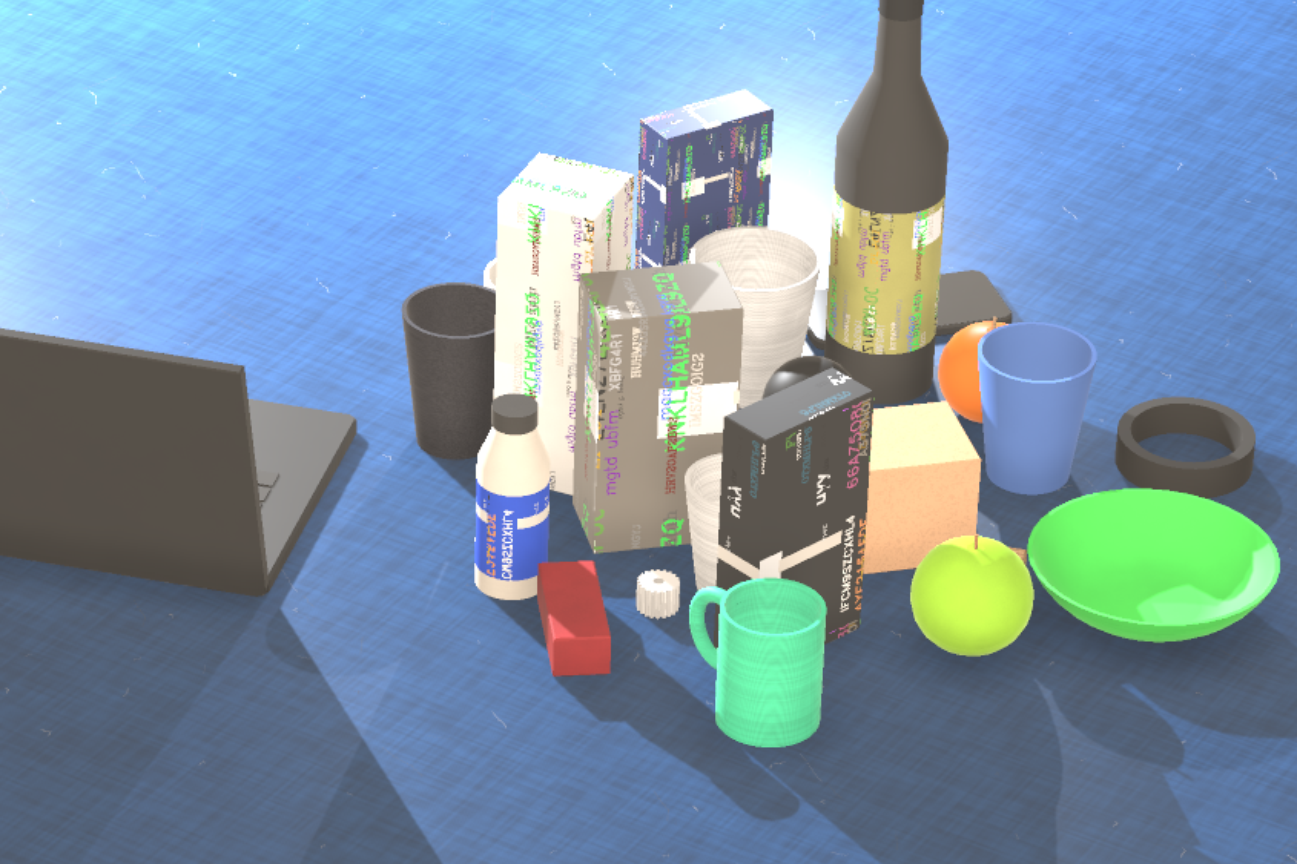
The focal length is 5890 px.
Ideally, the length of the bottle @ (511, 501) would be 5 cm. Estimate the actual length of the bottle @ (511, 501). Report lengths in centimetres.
14
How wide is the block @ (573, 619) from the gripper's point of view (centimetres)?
4
